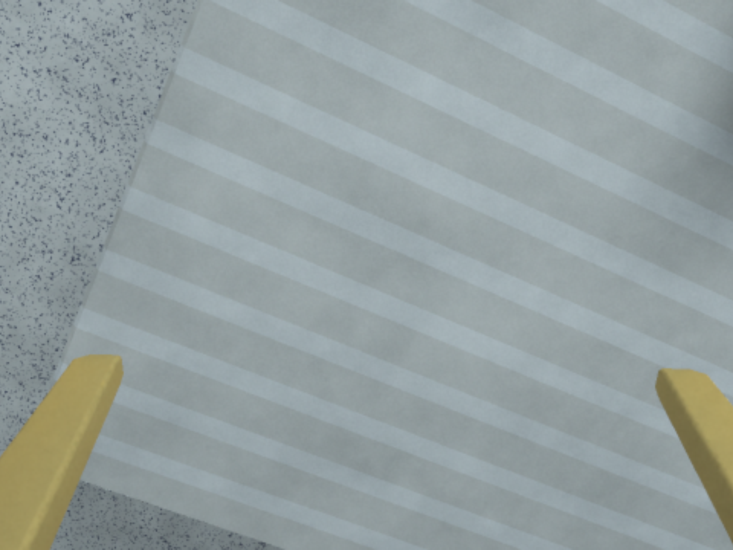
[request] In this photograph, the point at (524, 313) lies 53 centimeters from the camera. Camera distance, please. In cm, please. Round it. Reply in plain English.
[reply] The stated value is 53 centimeters.
